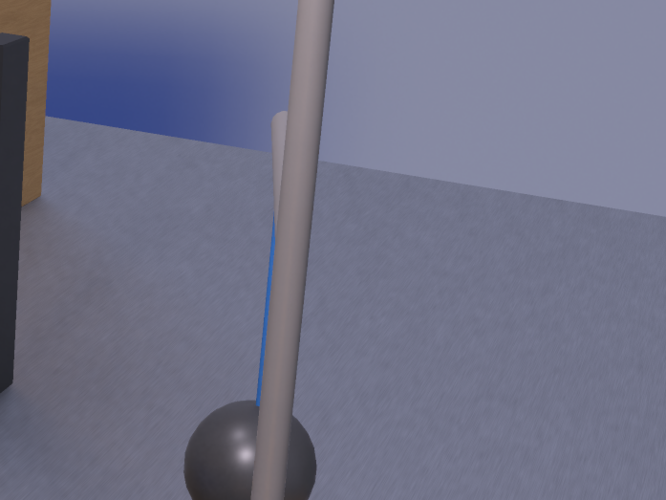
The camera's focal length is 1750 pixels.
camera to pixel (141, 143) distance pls About 5178 mm.
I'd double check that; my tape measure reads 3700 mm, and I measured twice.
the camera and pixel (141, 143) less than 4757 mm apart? Yes.
